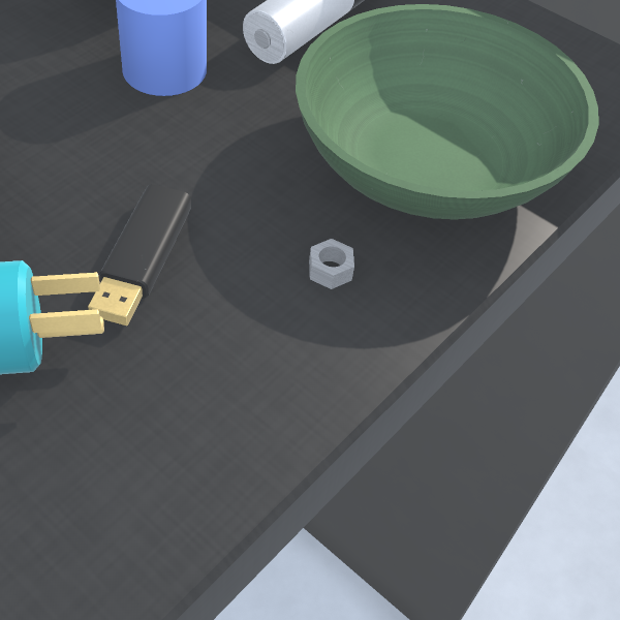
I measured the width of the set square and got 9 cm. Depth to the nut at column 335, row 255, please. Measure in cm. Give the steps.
Real size: about 1.3 cm
Endpoints: (309, 264), (353, 264)
Size in the image = 353 - 309 = 44 px
Focal length: about 910 px
Depth = focal length * real size / size in the image = 910 * 1.3 / 44 = 26.9 cm
